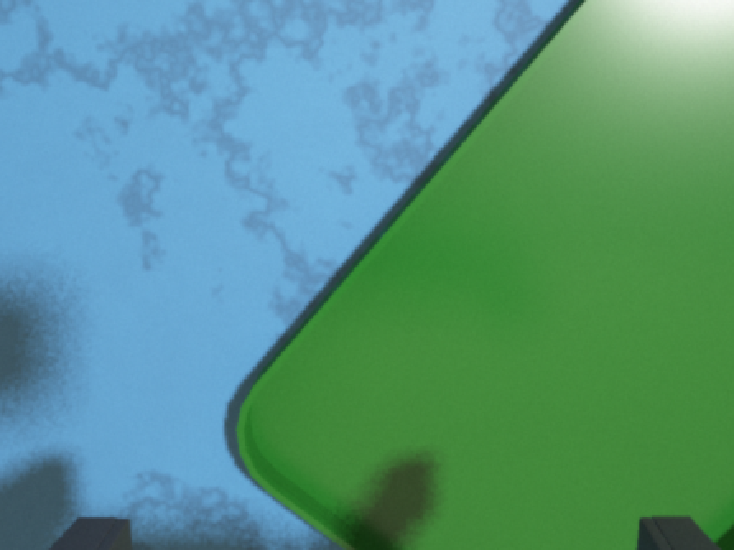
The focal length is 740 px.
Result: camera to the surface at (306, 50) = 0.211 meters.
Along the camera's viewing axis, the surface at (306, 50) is 0.211 meters out.
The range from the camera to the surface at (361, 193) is 0.22 meters.
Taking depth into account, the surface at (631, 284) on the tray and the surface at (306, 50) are 0.117 meters apart.
